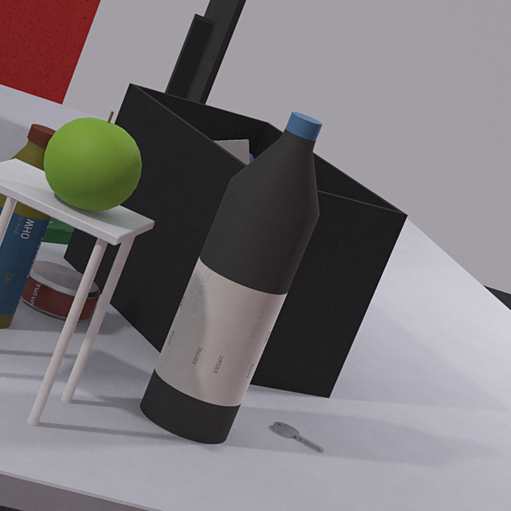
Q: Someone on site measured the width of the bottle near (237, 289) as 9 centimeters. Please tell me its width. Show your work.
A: Actual size ~ 9.0 cm (as stated)
Answer: 9.0 cm
